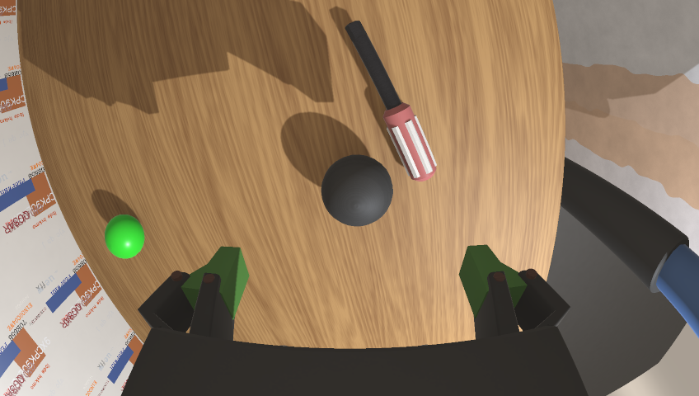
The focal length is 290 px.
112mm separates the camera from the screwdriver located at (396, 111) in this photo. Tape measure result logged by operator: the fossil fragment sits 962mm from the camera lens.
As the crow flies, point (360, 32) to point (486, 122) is 71mm.
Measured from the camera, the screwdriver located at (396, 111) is 112mm away.
